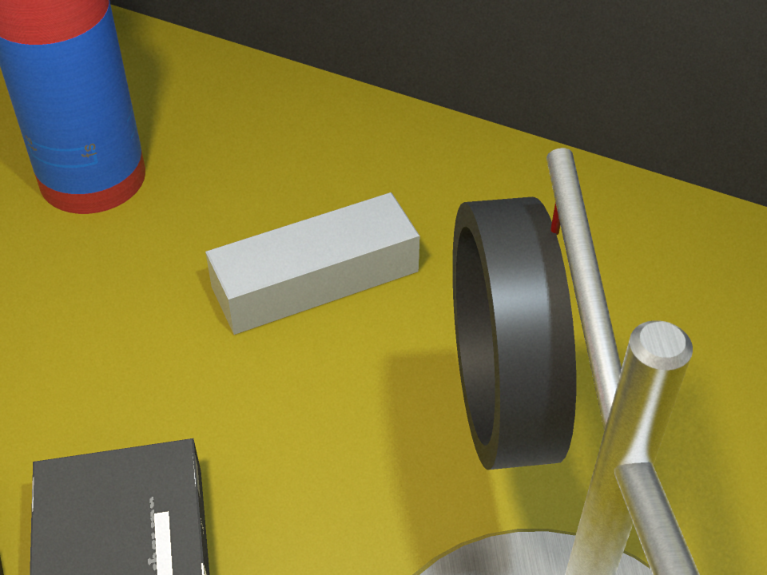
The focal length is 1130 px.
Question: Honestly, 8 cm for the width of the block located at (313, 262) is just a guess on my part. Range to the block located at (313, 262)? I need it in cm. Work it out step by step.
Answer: Physical size ≈ 4.2 cm
Edge pixels: (301, 221), (329, 301)
Apparent size = √((329 - 301)² + (301 - 221)²) = 85 px
Distance = focal length · physical size / apparent size = 1130 · 4.2 / 85 = 55.8 cm
